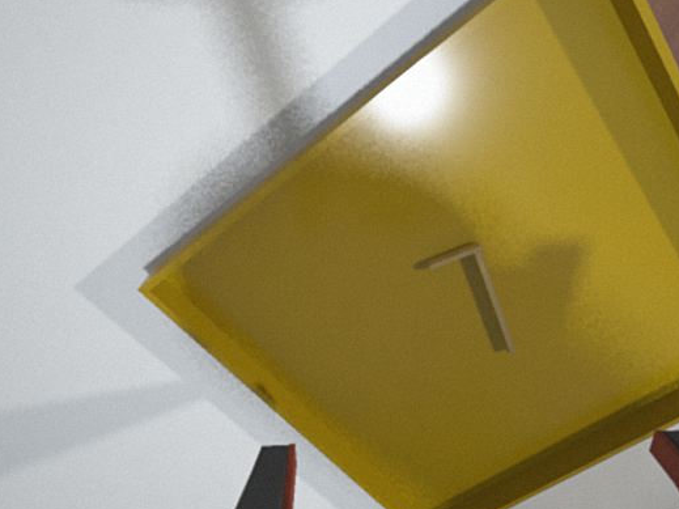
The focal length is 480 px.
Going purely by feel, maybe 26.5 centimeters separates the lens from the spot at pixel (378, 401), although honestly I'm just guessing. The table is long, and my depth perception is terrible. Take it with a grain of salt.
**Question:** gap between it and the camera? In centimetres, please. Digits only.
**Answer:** 21.2

